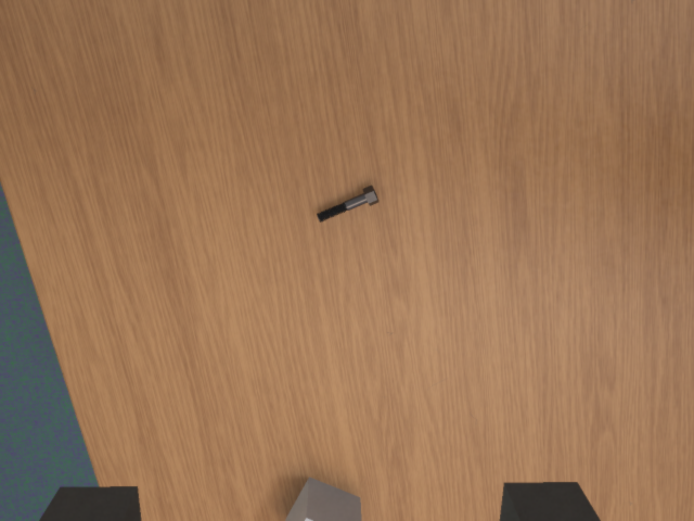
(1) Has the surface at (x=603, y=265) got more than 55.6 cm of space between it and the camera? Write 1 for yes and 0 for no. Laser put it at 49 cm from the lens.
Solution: 0
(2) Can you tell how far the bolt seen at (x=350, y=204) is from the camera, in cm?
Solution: 46.1 cm
